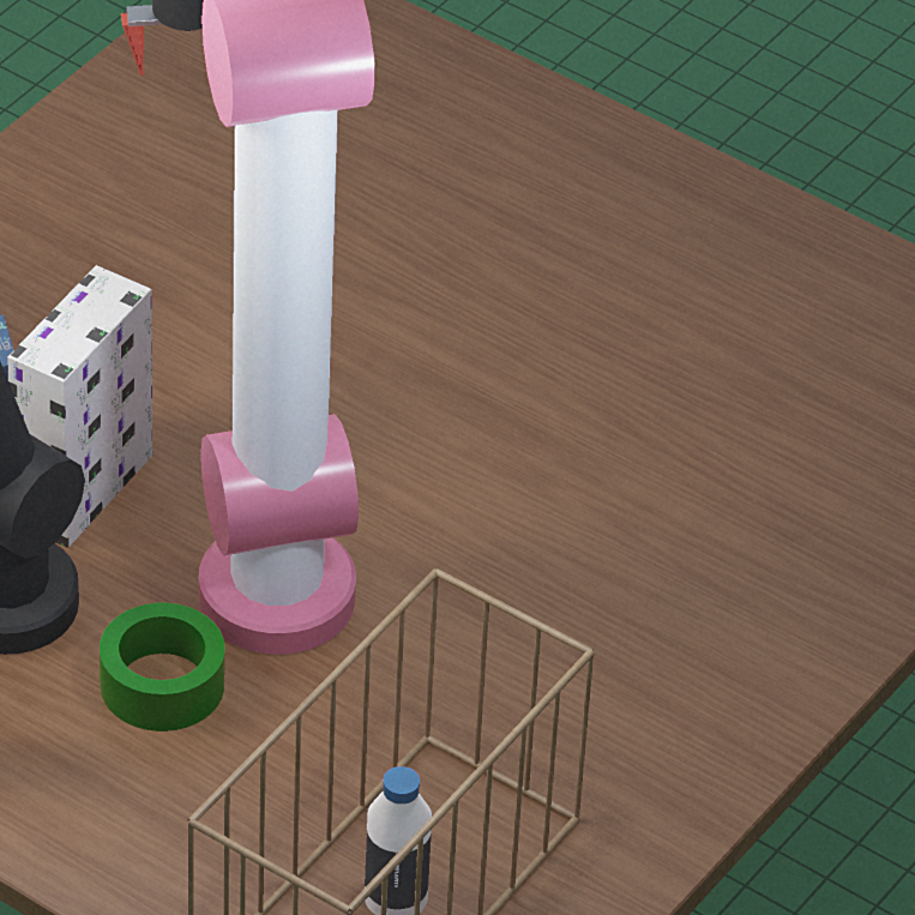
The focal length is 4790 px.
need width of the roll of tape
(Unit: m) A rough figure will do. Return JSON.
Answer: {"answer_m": 0.1}
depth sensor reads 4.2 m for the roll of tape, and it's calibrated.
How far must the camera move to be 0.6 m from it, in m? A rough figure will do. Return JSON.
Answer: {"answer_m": 3.6}
